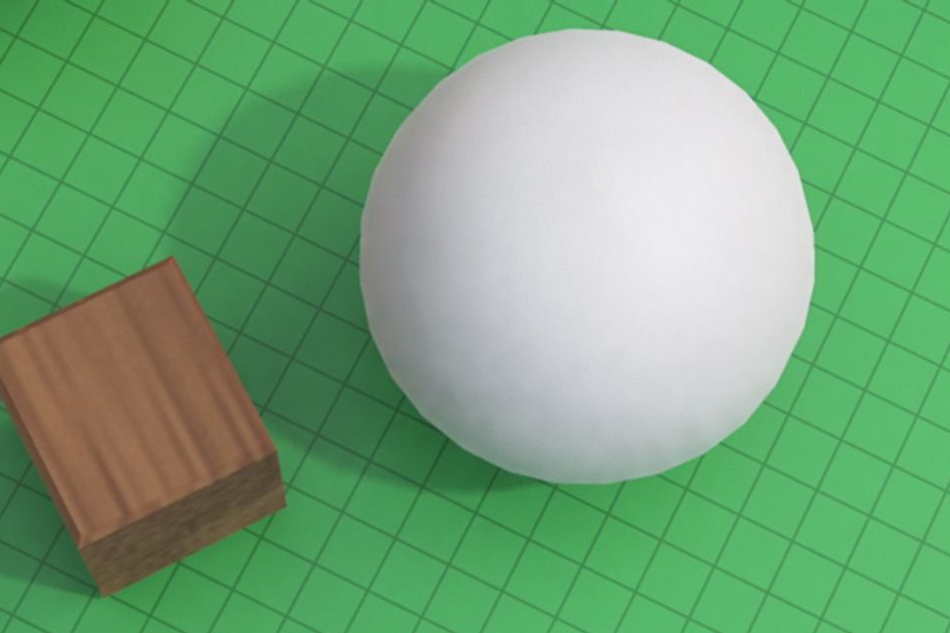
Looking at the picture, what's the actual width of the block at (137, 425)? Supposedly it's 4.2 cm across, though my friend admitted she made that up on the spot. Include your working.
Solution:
Distance from the camera ~ 37.2 cm
Edge pixels: (40, 474), (236, 374)
Span in the image = sqrt((236 - 40)**2 + (474 - 374)**2) = 220 px
Focal length ~ 2630 px
Real span = distance from the camera * span in the image / focal length = 37.2 * 220 / 2630 = 3.1 cm
